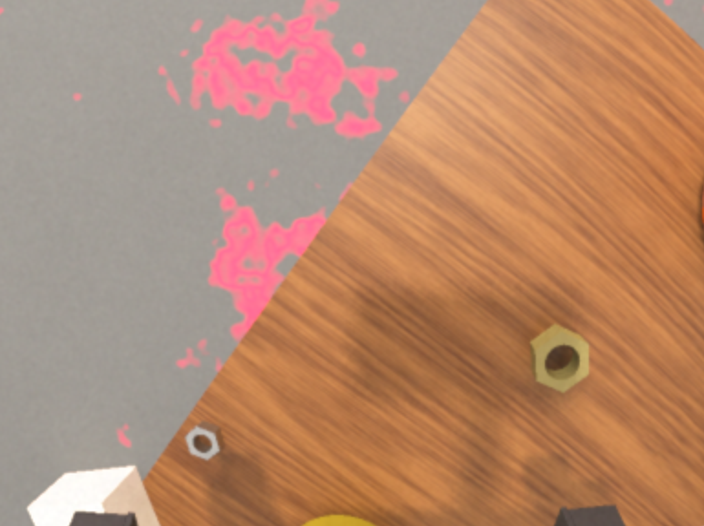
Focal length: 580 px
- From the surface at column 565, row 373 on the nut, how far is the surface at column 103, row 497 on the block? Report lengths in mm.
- 182 mm.
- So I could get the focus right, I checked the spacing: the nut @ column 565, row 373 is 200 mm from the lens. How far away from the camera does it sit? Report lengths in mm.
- 200 mm.
